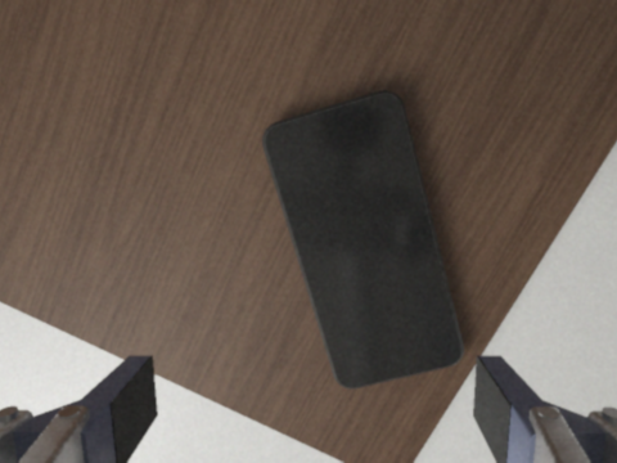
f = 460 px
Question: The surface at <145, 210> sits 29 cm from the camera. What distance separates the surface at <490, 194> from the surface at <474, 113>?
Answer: 4.8 cm

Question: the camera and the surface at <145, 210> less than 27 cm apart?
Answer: No

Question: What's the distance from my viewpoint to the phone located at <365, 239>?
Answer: 27.1 cm

